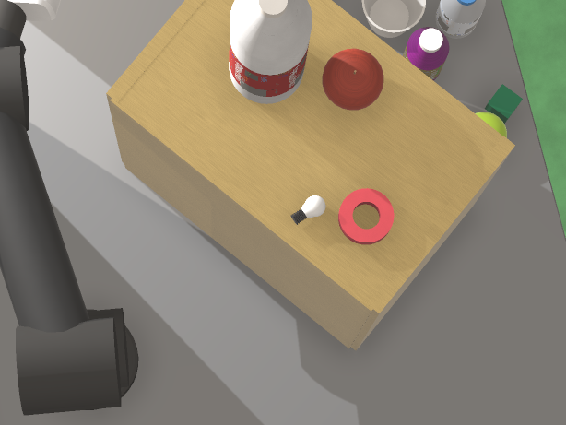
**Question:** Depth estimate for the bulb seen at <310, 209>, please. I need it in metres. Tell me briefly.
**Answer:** That's 2.6 m.

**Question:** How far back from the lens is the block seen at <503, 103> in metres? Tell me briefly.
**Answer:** Roughly 3 m from the viewpoint.

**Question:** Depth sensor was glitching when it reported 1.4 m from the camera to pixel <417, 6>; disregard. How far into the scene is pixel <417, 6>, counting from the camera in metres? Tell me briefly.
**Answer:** About 3 m.

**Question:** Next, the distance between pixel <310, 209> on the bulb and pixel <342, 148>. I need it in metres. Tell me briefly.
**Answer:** roughly 0.1 m

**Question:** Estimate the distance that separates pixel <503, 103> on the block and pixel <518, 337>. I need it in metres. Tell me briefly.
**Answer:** They're about 0.3 m apart.

